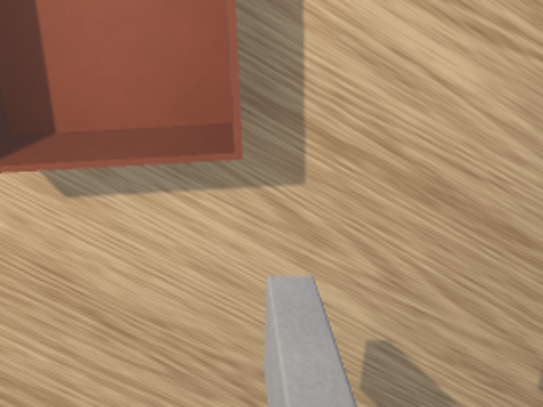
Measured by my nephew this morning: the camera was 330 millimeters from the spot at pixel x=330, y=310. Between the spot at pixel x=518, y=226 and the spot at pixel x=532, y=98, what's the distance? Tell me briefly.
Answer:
60 millimeters
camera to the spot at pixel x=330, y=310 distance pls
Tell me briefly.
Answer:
No need to estimate: it's 330 millimeters.
